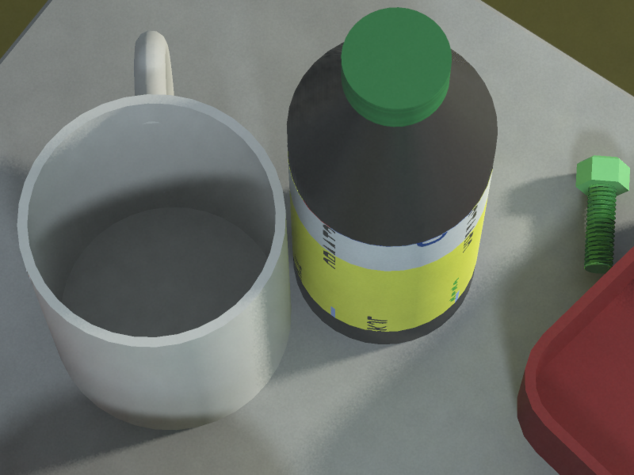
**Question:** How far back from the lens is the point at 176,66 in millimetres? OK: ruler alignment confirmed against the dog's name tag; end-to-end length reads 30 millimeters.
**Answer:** Roughly 832 millimeters.

